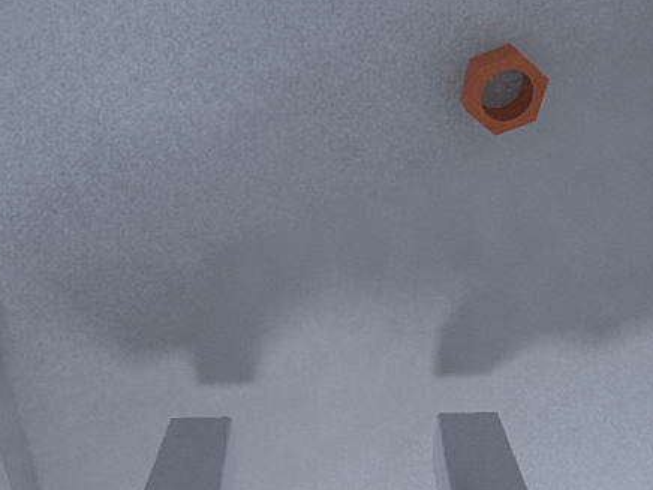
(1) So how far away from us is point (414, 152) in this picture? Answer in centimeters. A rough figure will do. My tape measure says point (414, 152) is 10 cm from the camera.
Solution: I'll go with the given 10 cm.
